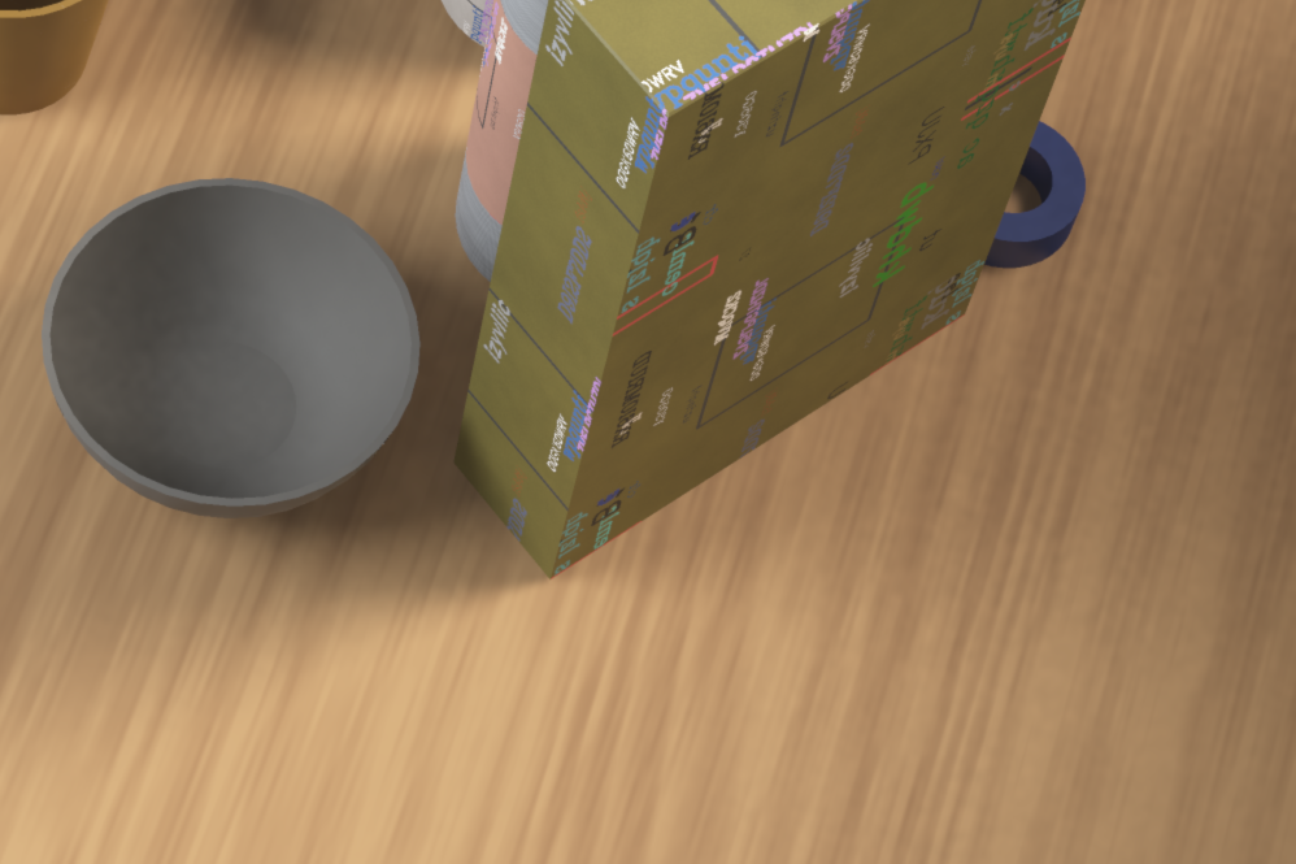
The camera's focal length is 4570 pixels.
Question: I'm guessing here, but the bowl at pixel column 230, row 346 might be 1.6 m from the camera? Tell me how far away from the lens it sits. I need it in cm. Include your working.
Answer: Real span ≈ 12.7 cm
Edges: (104, 218), (356, 471)
Span in pixels = sqrt((356 - 104)^2 + (471 - 218)^2) = 357 px
Distance from the camera = focal length * real span / span in pixels = 4570 * 12.7 / 357 = 162.6 cm
